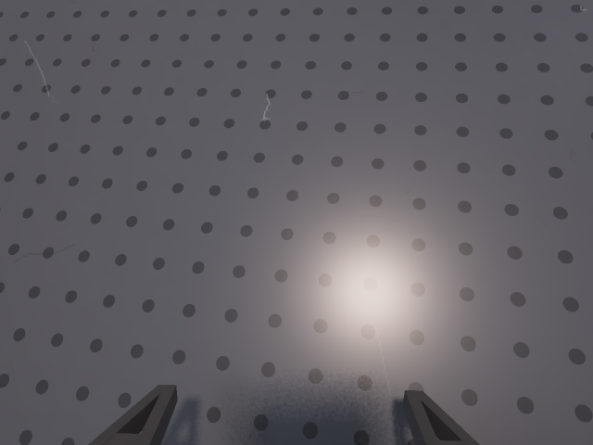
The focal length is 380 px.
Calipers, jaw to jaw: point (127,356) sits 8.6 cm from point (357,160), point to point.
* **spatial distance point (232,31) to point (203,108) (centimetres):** 3.5
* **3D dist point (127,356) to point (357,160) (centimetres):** 8.6
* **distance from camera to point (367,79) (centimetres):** 12.5
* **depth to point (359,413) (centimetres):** 9.2
